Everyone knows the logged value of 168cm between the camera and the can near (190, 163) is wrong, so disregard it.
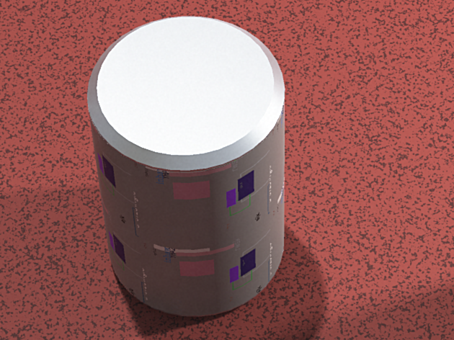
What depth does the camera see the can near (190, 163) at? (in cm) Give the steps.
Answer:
Real size ~ 7.2 cm
Opposite edges: (96, 166), (284, 166)
Size in pixels = 284 - 96 = 188 px
Focal length ~ 1750 px
Depth = focal length * real size / size in pixels = 1750 * 7.2 / 188 = 67.0 cm
